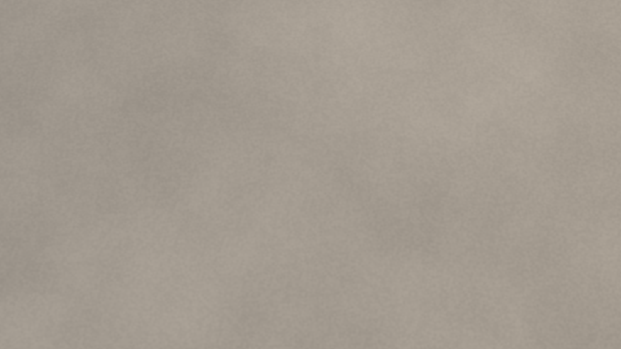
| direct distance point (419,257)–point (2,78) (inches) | 3.6 |
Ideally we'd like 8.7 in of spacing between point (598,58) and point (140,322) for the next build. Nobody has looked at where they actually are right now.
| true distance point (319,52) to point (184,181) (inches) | 1.6 |
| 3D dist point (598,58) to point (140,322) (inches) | 4.3 |
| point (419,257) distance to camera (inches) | 14.2 |
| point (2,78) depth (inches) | 14.9 |
